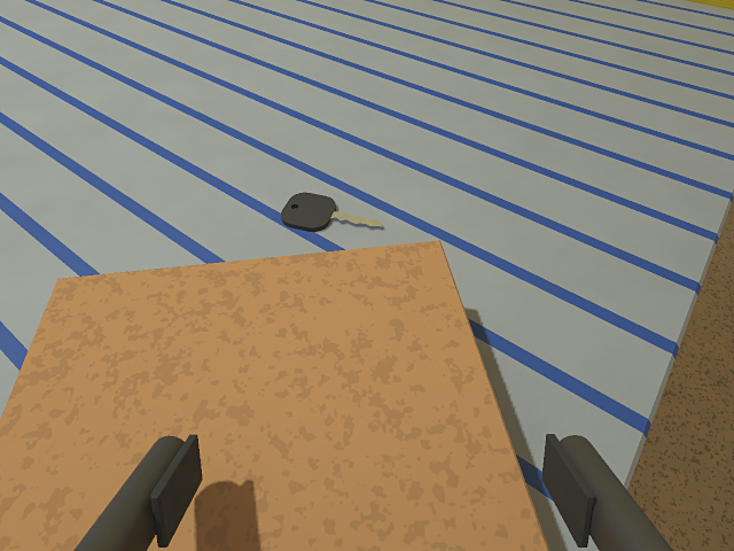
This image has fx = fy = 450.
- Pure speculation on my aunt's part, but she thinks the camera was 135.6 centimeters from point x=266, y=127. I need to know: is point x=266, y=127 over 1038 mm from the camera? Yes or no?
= No
